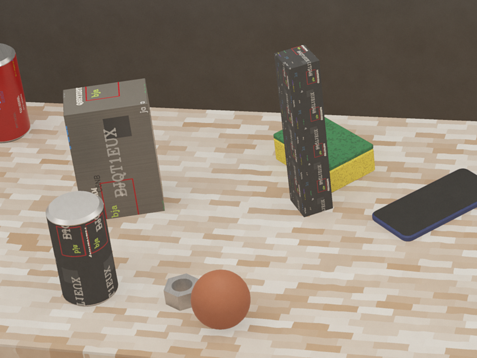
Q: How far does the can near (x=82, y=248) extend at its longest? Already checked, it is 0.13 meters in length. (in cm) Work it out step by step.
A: Physical size ≈ 13.0 cm (as stated)
There's nothing to calculate: the length is 13.0 cm.
